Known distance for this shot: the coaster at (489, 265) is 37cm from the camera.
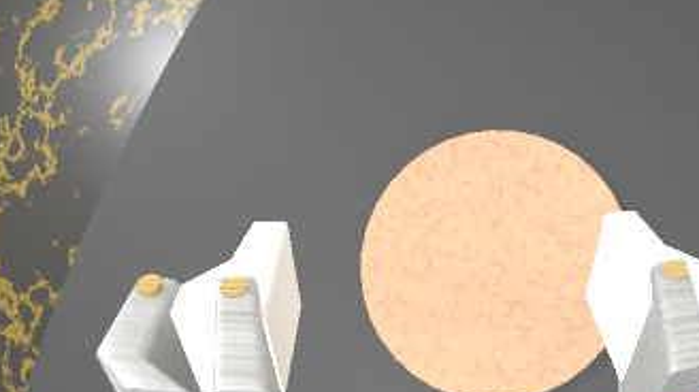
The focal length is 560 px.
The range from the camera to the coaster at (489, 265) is 37cm.
